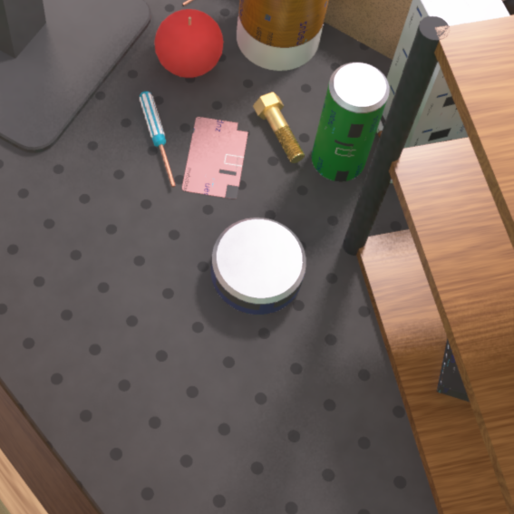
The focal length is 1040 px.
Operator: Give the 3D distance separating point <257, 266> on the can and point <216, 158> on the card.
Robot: 13.9 centimeters.
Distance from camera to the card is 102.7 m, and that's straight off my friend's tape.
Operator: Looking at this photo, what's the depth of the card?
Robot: It looks closer to 102.7 centimeters, so I'd double-check that 102.7 m.
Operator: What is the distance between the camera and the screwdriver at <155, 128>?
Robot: 103.1 centimeters.
